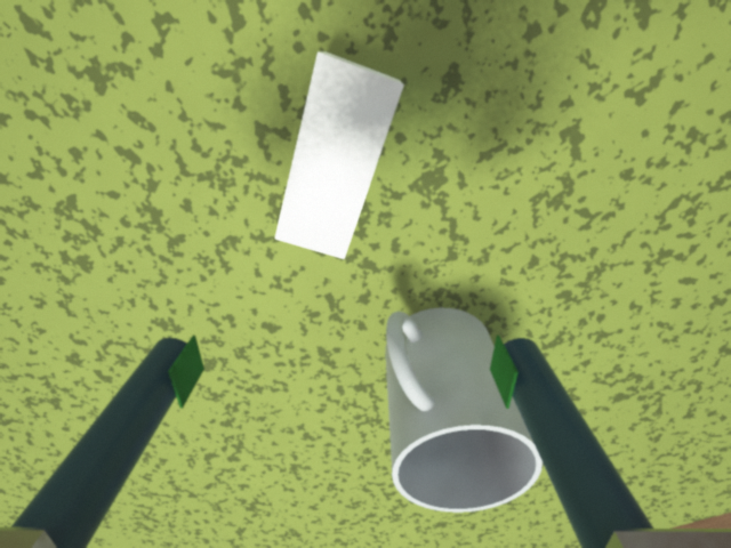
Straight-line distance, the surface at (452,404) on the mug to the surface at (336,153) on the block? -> approx. 0.144m
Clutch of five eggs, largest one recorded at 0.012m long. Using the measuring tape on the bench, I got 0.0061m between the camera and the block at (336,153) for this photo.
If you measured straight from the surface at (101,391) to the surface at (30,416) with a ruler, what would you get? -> approx. 0.084m
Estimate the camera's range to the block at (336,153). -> About 0.18m, going by the photo. Is 0.0061m a typo?
